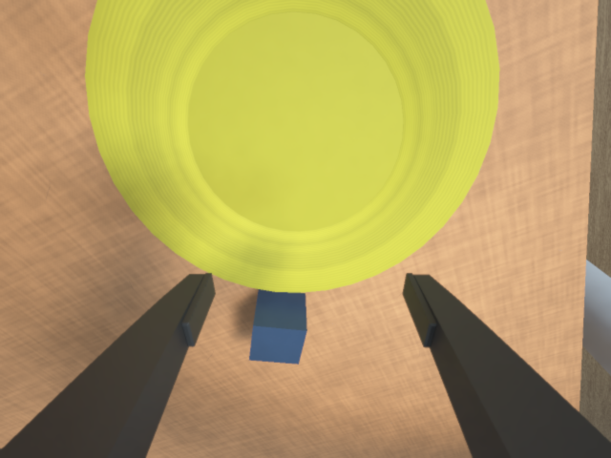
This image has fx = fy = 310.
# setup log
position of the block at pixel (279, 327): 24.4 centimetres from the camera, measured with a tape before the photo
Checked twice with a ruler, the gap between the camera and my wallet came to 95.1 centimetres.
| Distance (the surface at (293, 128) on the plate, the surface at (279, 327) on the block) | 15.1 centimetres |
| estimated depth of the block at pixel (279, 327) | 24.4 centimetres |
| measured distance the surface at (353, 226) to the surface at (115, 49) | 18.4 centimetres |
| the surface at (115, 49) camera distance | 16.6 centimetres |
